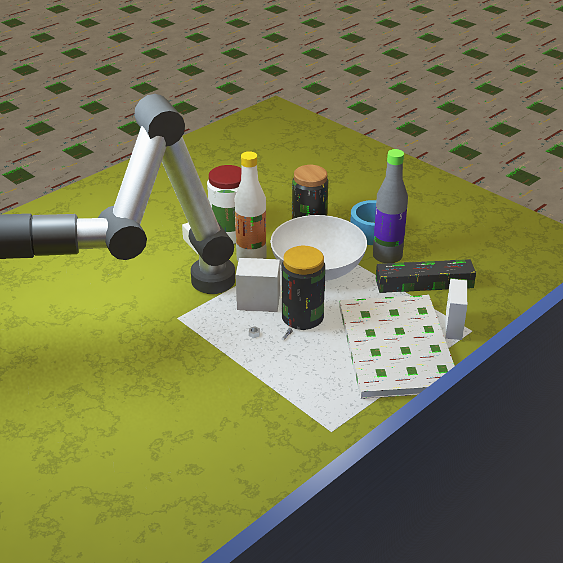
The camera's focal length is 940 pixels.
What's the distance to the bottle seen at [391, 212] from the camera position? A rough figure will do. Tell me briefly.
Around 1.8 metres.
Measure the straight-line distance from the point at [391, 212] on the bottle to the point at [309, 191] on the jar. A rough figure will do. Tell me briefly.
Straight line: 0.2 metres.
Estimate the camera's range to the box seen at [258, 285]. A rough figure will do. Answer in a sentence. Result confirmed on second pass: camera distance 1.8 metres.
It's 1.8 metres, as stated.
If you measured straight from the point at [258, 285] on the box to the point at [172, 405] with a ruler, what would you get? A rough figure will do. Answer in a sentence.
I get 0.3 metres.
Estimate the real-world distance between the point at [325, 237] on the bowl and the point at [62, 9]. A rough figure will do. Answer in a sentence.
I get 4.4 metres.
